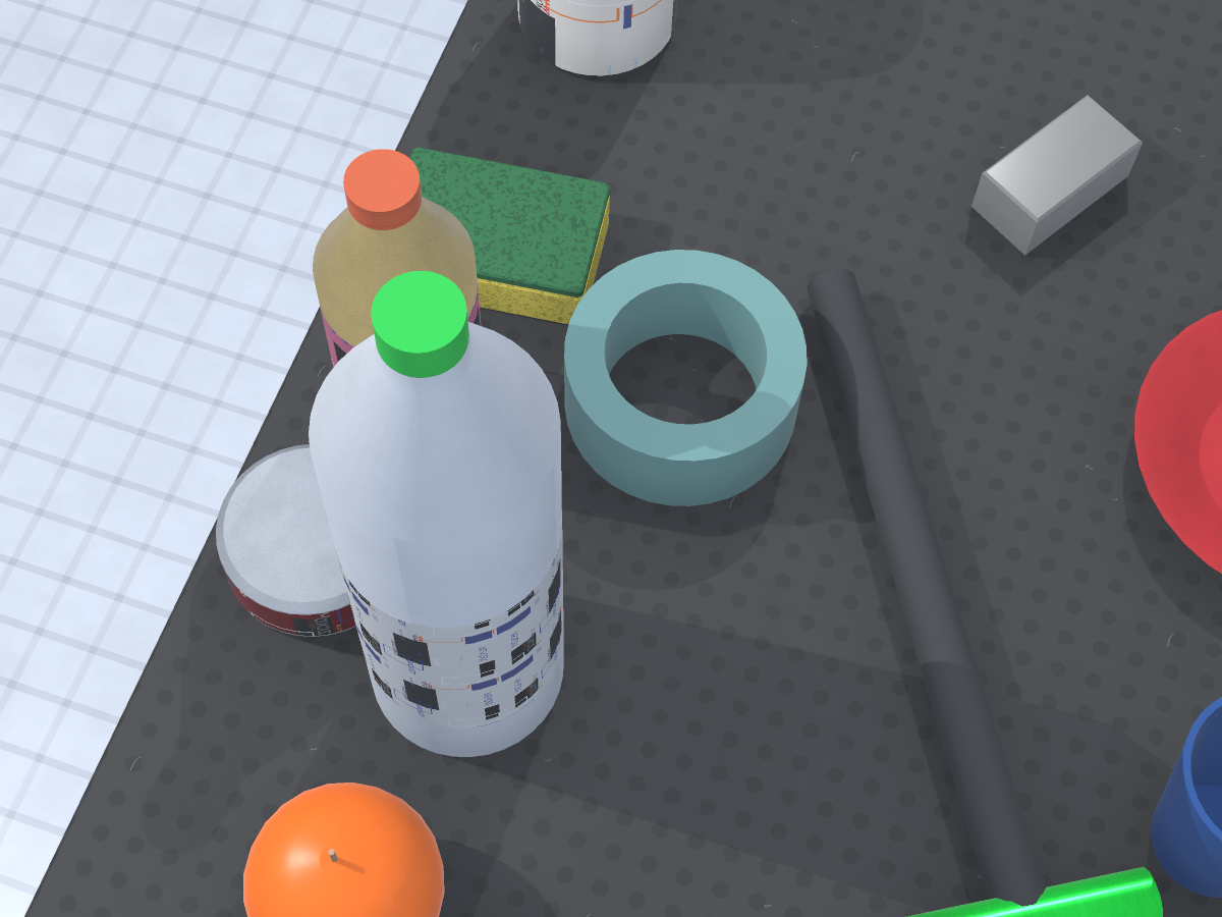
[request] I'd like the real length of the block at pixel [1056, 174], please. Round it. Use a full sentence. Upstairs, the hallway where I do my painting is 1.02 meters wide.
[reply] The span of the block at pixel [1056, 174] along its longest direction is 0.08 meters.
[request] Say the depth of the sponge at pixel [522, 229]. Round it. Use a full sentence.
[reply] The z-distance from the camera to the sponge at pixel [522, 229] is 0.95 meters.
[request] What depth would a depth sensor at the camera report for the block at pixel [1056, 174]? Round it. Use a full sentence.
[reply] Along the camera's viewing axis, the block at pixel [1056, 174] is 0.98 meters out.
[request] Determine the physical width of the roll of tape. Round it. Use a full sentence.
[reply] The roll of tape measures 0.11 meters across.
